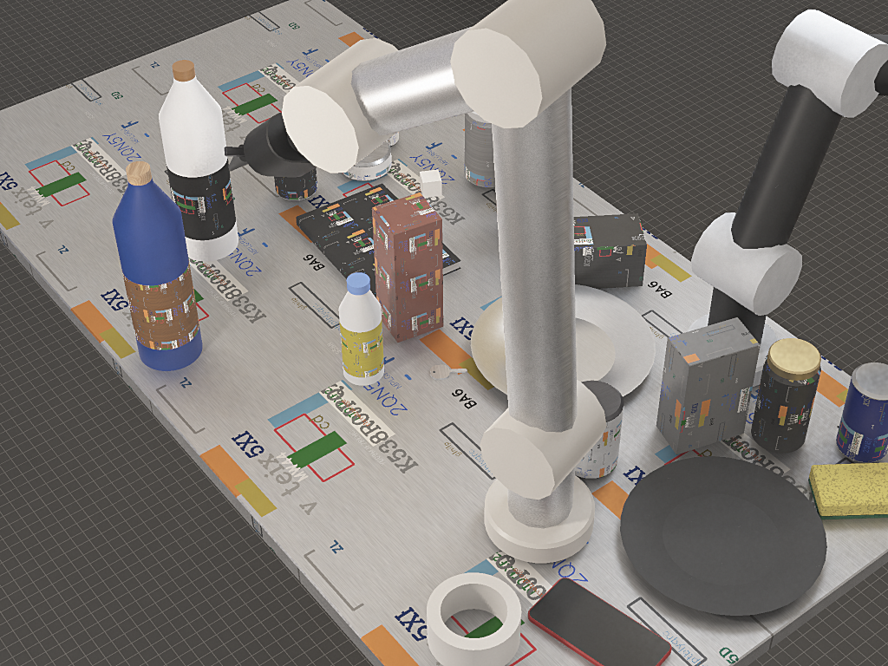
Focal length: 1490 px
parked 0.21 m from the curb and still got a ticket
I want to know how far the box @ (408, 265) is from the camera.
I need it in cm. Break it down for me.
Actual size ~ 9.5 cm
Edge pixels: (374, 269), (442, 265)
Size in pixels = sqrt((442 - 374)**2 + (269 - 265)**2) = 68 px
Distance = focal length * actual size / size in pixels = 1490 * 9.5 / 68 = 208.2 cm
